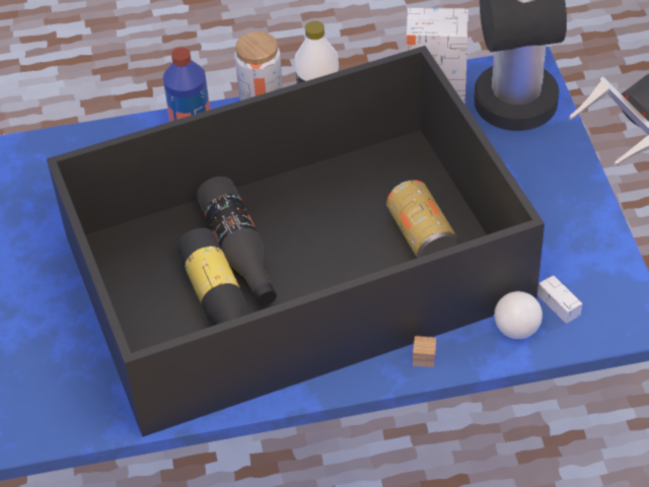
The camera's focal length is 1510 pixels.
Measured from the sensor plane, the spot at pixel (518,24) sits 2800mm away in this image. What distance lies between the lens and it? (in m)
2.8 metres.
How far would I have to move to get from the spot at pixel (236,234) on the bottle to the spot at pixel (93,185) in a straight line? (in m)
0.28 metres.
